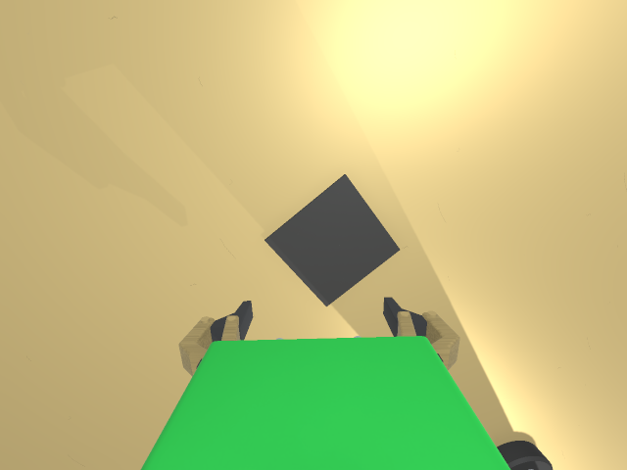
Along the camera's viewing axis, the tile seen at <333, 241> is 202 millimetres out.
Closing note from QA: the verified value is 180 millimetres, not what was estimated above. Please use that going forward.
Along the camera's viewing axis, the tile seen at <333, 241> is 180 millimetres out.
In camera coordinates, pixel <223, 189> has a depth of 163 millimetres.
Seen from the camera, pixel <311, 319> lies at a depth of 198 millimetres.
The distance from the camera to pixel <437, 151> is 175 millimetres.
